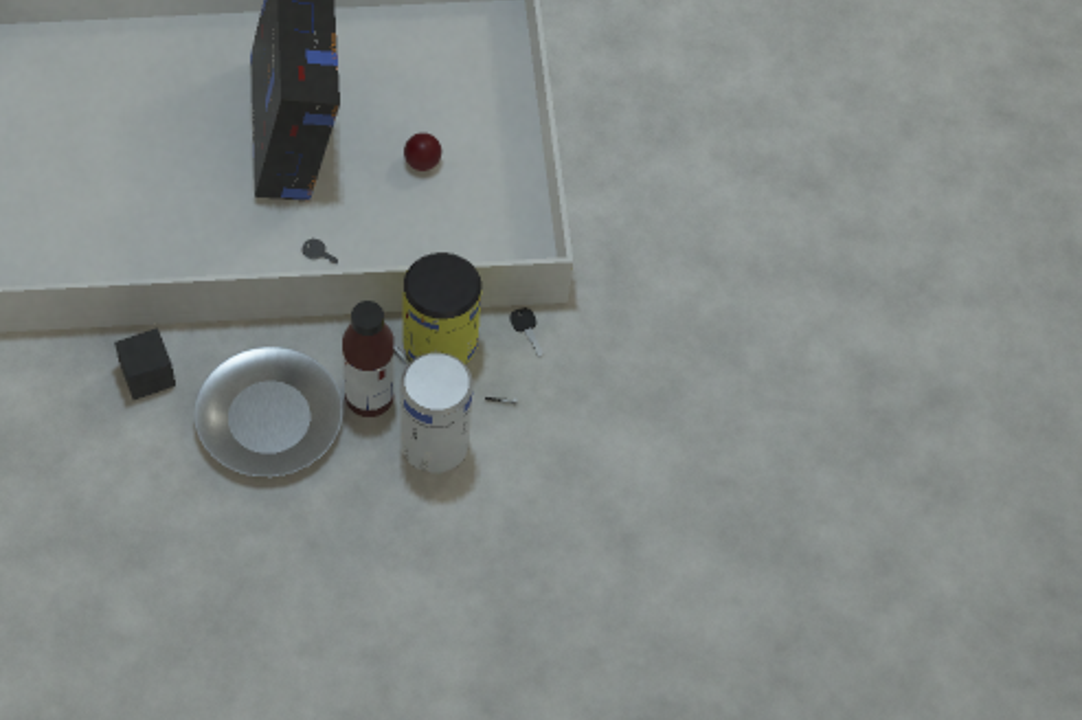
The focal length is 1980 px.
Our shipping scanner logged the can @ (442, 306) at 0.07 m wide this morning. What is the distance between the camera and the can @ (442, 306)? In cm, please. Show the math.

True size = 7.0 cm (as stated)
Edge pixels: (404, 308), (479, 308)
Size in pixels = 479 - 404 = 75 px
Distance = focal length * true size / size in pixels = 1980 * 7.0 / 75 = 184.8 cm
